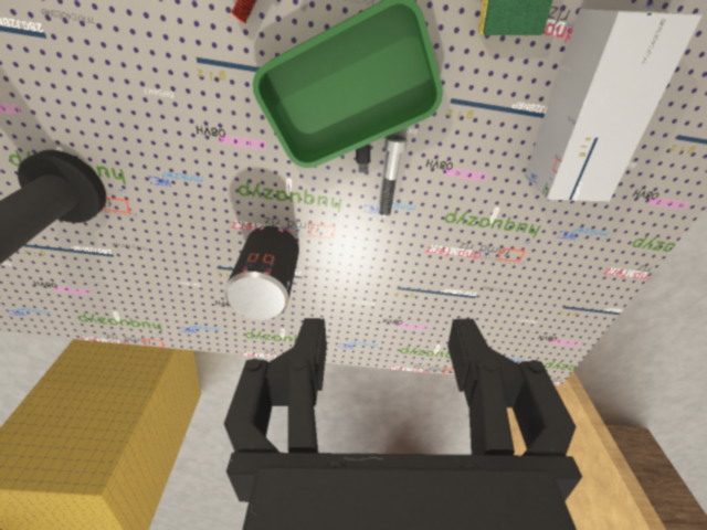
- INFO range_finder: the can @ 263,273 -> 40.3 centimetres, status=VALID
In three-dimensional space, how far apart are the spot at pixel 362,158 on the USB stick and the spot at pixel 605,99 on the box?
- 24 centimetres
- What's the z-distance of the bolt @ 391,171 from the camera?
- 42.1 centimetres
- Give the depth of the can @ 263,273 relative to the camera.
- 40.3 centimetres
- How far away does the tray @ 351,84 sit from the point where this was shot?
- 38.1 centimetres
